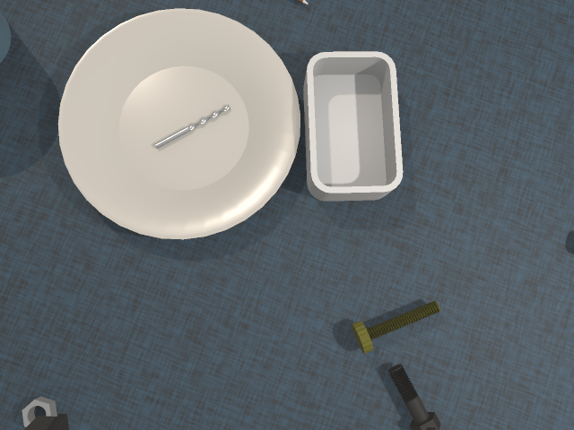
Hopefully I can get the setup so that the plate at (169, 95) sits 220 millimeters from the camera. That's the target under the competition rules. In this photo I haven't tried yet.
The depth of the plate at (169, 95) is 325 millimeters.
